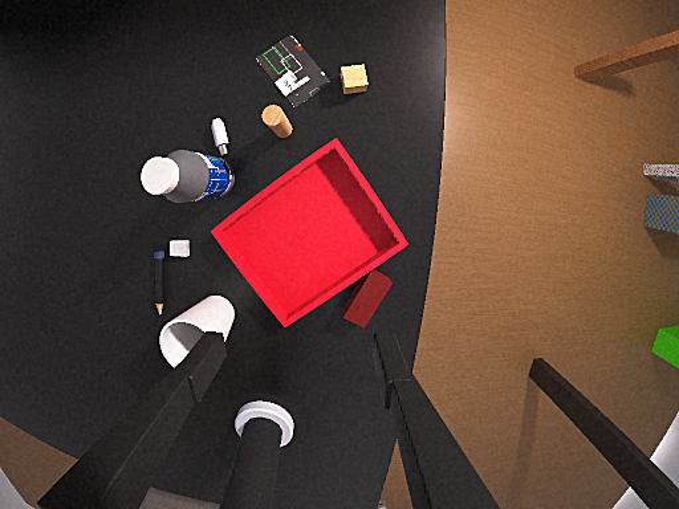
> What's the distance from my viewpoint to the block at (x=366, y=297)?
~371 mm
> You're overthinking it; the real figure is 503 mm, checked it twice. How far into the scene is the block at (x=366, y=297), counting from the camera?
503 mm
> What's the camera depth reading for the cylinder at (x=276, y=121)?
~372 mm
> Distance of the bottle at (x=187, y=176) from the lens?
~328 mm
